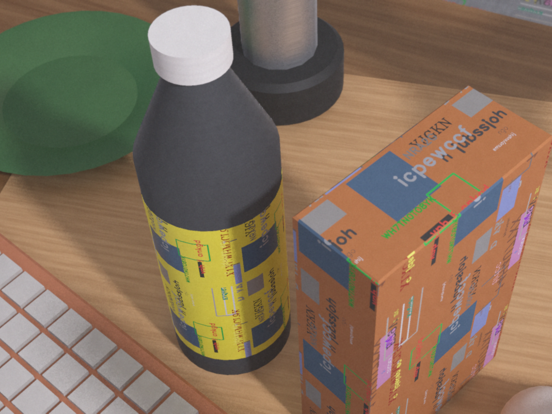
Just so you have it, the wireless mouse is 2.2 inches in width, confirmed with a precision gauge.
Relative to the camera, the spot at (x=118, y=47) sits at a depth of 24.1 inches.
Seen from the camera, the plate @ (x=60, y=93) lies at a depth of 23.3 inches.
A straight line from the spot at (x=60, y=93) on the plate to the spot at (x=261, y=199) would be 10.8 inches long.
